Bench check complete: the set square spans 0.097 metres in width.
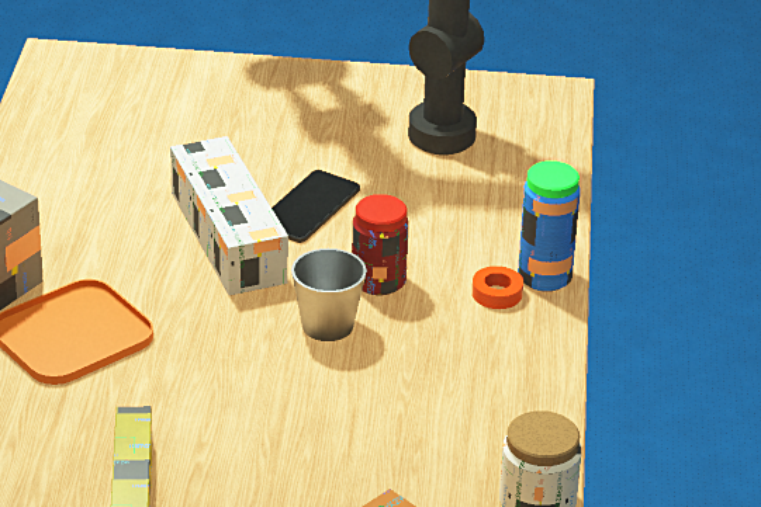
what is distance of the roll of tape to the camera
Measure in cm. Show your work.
Real size: about 5.8 cm
Edges: (473, 287), (522, 287)
Apparent size = 522 - 473 = 49 px
Focal length: about 2370 px
Depth = focal length * real size / apparent size = 2370 * 5.8 / 49 = 280.5 cm
